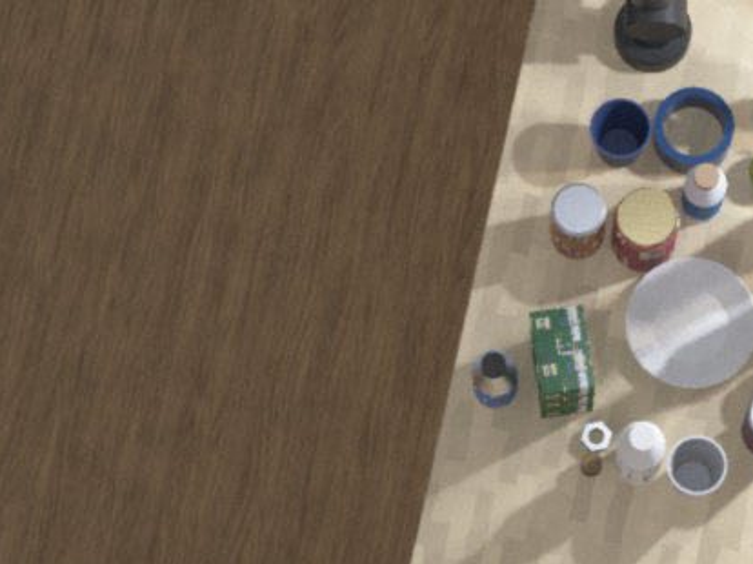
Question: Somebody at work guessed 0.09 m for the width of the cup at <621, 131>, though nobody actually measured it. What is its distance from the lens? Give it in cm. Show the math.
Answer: Real size ≈ 7.3 cm
Endpoints: (590, 132), (650, 132)
Size in pixels = 650 − 590 = 60 px
Focal length ≈ 2650 px
Depth = focal length × real size ÷ size in pixels = 2650 × 7.3 ÷ 60 = 322.4 cm
